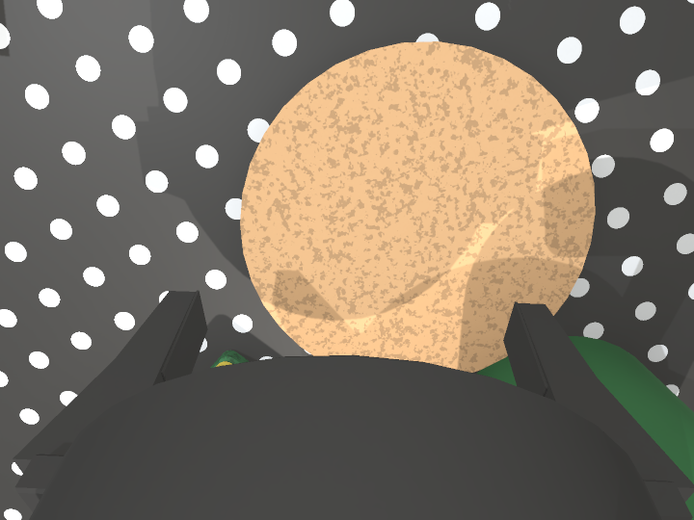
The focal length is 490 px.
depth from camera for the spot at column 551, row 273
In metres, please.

about 0.148 metres

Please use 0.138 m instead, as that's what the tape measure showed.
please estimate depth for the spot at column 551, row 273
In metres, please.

0.138 metres

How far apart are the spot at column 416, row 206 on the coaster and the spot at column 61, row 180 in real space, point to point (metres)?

about 0.097 metres

